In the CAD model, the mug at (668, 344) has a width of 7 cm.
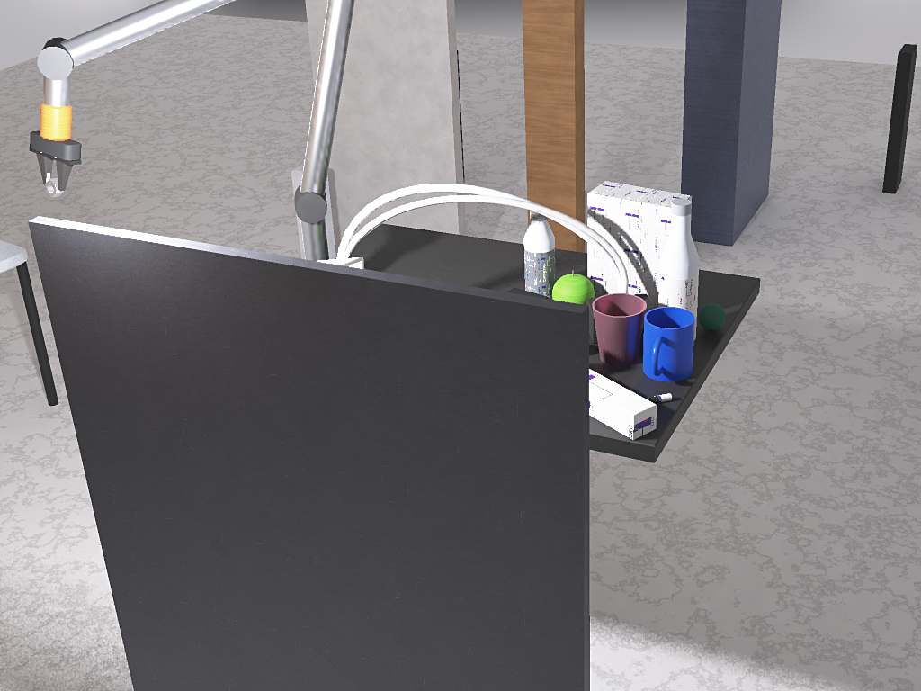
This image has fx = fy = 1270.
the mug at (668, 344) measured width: 7 cm
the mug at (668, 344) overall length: 11 cm
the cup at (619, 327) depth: 187 cm
